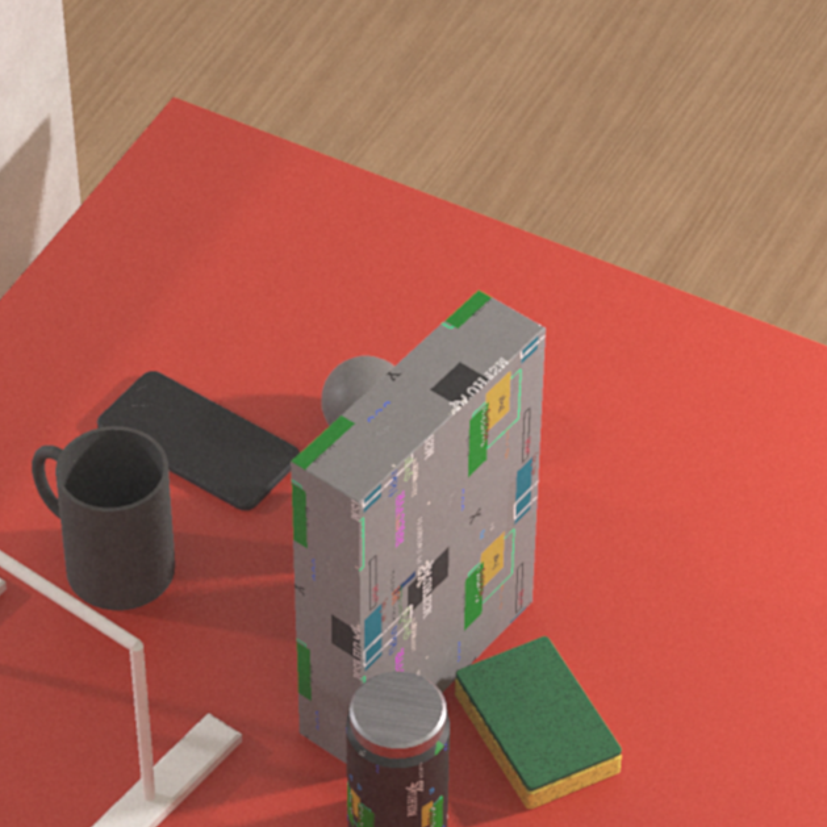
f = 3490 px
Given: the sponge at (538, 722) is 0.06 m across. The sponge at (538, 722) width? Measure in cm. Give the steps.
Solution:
Physical span ≈ 6.0 cm (from the question)
Answer: 6.0 cm
